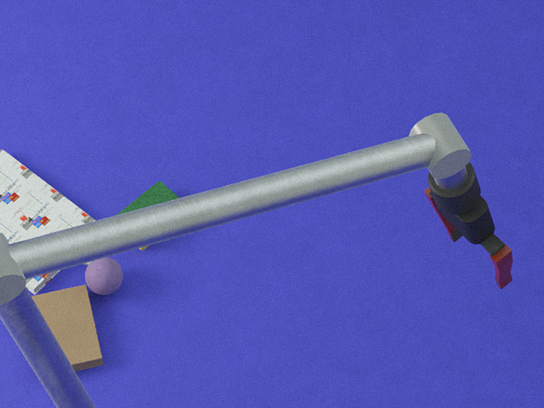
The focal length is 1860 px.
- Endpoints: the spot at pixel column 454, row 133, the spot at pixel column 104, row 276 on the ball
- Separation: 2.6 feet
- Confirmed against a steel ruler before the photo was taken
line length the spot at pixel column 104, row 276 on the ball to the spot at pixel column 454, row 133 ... 2.6 feet.
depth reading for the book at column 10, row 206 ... 9.5 feet.
